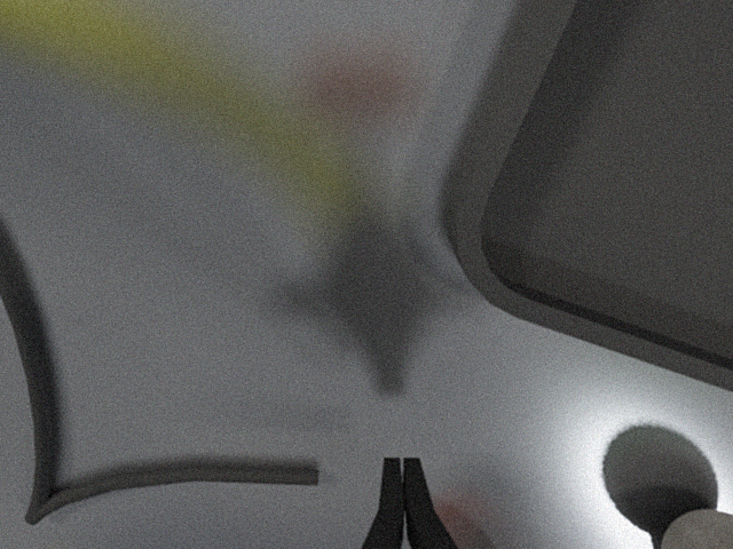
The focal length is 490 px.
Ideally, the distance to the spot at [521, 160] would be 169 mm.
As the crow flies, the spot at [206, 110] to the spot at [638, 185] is 124 mm.
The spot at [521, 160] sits 138 mm from the camera.
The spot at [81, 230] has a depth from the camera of 147 mm.
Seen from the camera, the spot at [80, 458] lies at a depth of 175 mm.
